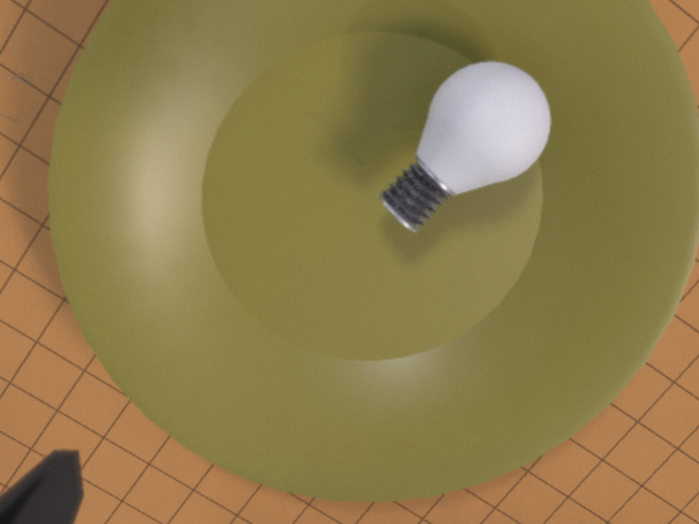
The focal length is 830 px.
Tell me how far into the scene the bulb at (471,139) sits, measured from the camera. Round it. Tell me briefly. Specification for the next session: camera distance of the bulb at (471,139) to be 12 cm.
Around 16 cm.
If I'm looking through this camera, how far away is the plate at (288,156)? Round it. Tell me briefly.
Roughly 19 cm from the viewpoint.
